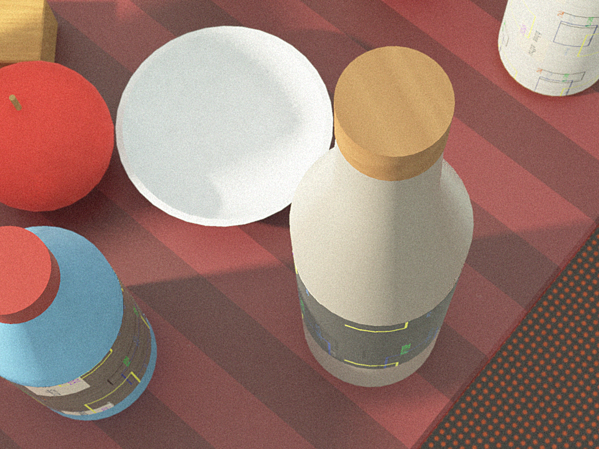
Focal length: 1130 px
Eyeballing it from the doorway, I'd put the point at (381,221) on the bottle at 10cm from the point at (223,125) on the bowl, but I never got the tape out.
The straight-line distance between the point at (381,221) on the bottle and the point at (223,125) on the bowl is 21.8cm.
